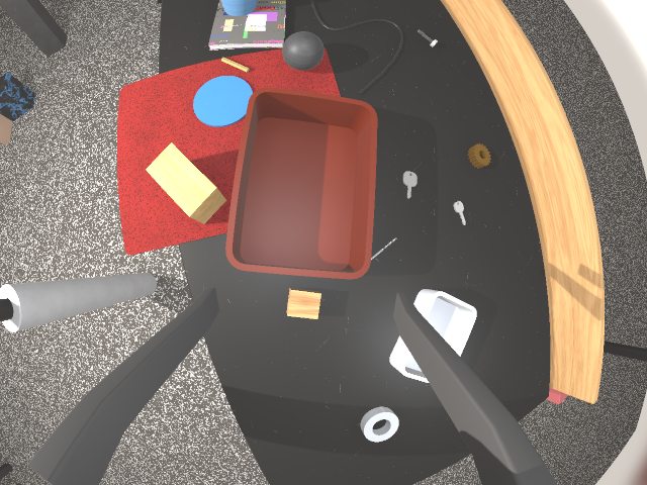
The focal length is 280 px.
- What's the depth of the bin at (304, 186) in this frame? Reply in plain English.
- Approximately 39.5 cm.
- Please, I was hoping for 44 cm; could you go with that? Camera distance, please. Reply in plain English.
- About 39.5 cm.
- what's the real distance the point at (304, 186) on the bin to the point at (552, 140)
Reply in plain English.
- Straight line: 50.9 cm.
